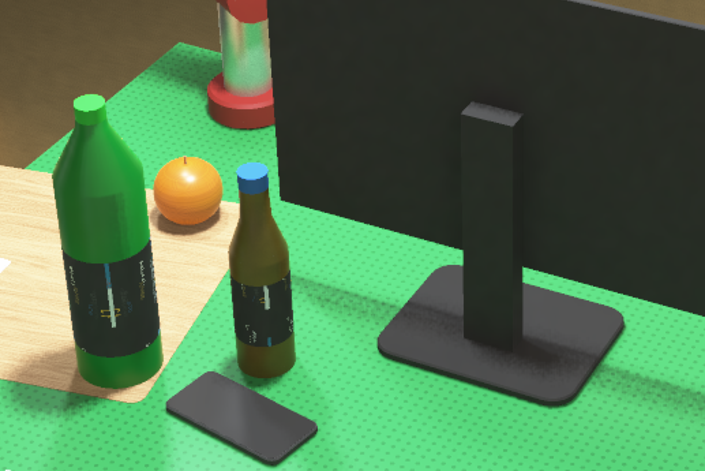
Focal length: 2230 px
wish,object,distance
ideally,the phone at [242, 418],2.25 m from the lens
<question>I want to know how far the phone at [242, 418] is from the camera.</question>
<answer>Maybe 2.2 m.</answer>
